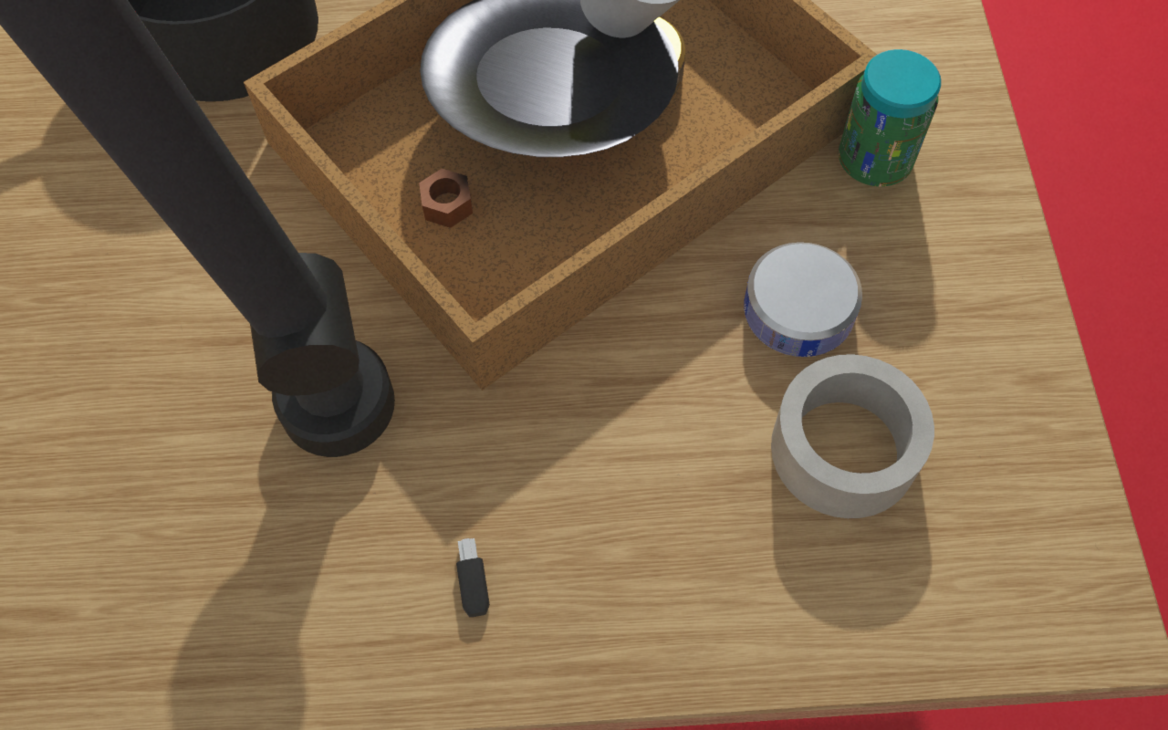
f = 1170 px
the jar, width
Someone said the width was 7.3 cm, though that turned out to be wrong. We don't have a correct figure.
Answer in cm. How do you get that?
Distance ≈ 89.0 cm
Opposite edges: (851, 105), (927, 130)
Size in pixels = √((927 − 851)² + (130 − 105)²) = 80 px
Real size = distance × size in pixels ÷ focal length = 89.0 × 80 ÷ 1170 = 6.1 cm
